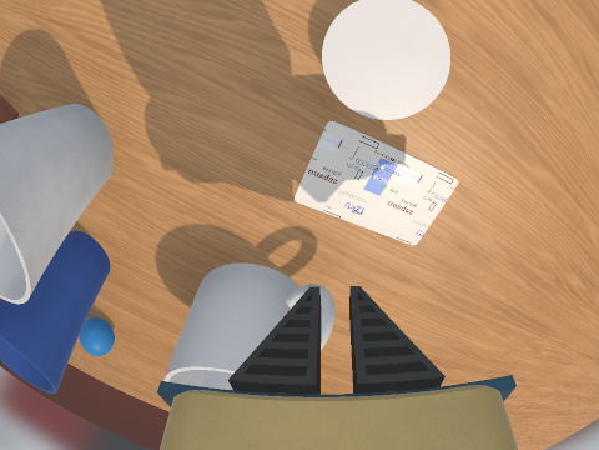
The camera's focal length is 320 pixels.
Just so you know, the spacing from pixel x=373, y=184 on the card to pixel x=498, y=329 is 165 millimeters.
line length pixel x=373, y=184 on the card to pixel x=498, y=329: 165 millimeters.
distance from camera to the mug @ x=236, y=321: 147 millimeters.
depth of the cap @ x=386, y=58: 95 millimeters.
